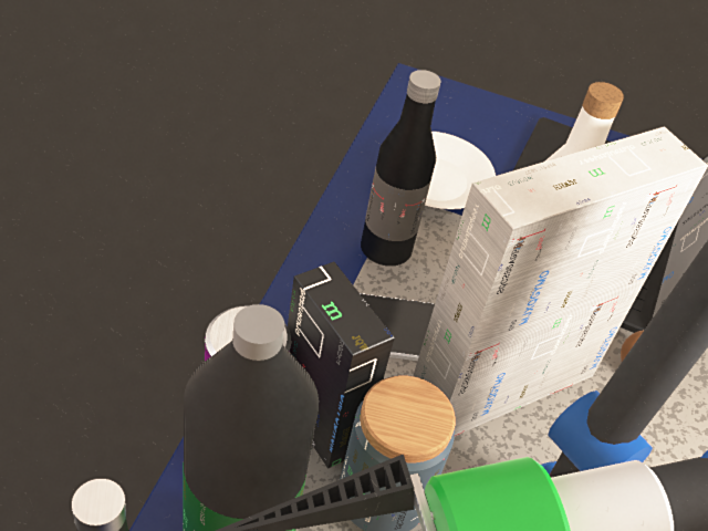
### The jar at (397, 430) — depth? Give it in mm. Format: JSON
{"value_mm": 712}

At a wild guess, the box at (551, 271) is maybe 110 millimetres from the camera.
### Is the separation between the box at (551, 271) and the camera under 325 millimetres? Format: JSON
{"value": false}

